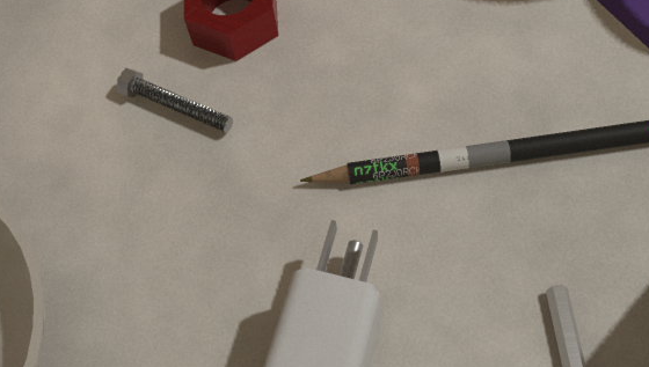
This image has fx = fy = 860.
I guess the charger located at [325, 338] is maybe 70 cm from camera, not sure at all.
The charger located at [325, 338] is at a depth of 23.6 cm.
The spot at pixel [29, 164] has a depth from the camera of 30 cm.
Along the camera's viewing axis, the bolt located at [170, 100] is 29.9 cm out.
